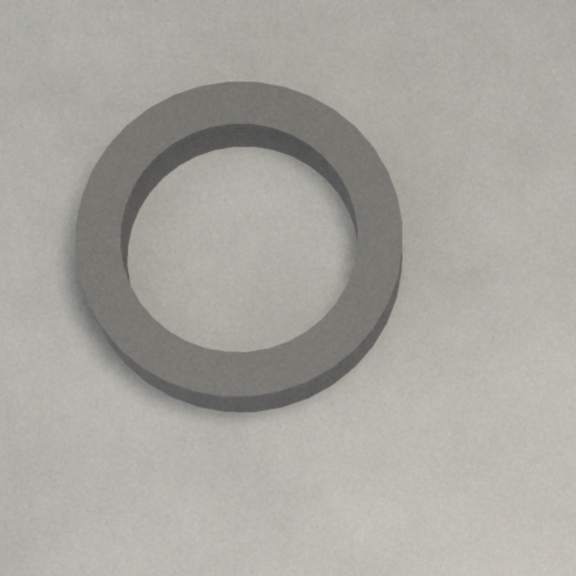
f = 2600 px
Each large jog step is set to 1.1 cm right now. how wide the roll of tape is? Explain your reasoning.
Depth ≈ 83.1 cm
Endpoints: (75, 246), (401, 246)
Size in the image = 401 − 75 = 326 px
Physical size = depth × size in the image ÷ focal length = 83.1 × 326 ÷ 2600 = 10.4 cm
